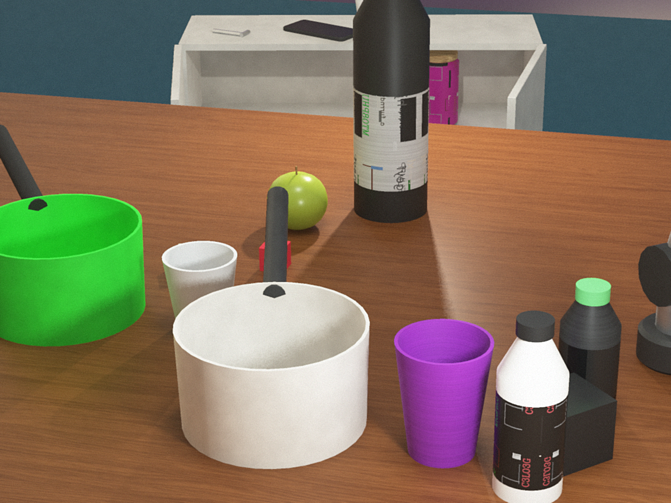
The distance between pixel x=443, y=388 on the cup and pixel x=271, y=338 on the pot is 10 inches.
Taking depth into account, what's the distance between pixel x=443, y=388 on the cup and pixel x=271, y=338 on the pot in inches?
10
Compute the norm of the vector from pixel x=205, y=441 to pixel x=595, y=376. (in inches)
15
